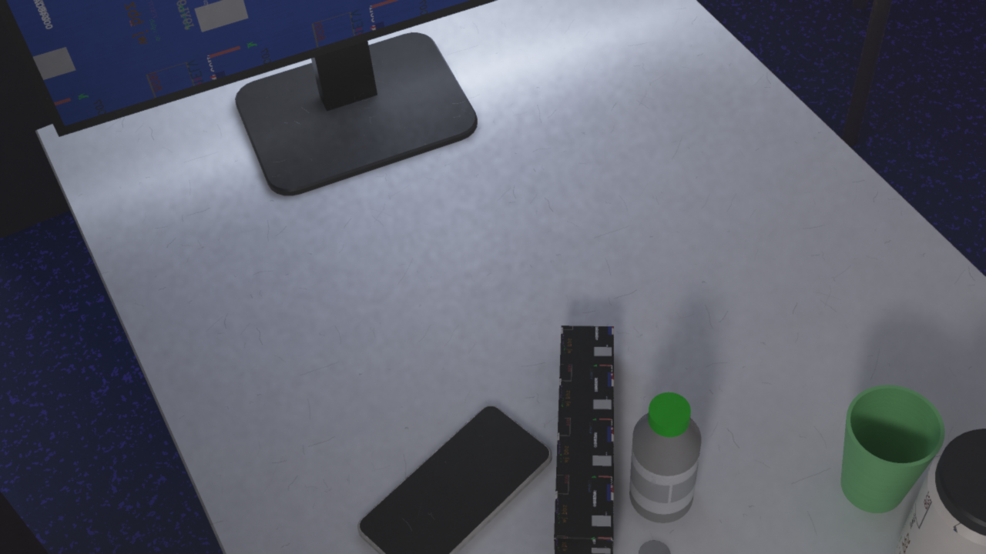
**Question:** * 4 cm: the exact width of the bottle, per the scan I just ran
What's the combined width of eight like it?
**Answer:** 32 cm

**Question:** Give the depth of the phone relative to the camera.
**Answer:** 81 cm

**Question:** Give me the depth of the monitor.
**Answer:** 94 cm

